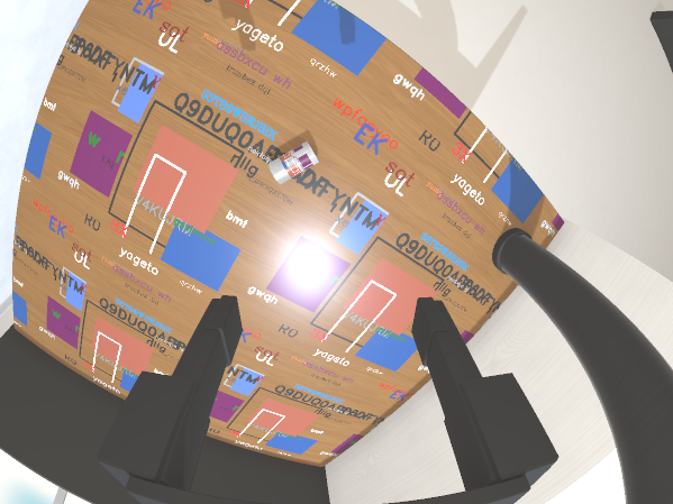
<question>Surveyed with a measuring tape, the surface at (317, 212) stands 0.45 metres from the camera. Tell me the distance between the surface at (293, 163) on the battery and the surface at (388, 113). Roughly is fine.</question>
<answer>0.15 metres</answer>
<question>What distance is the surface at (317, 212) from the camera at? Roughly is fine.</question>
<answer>0.45 metres</answer>
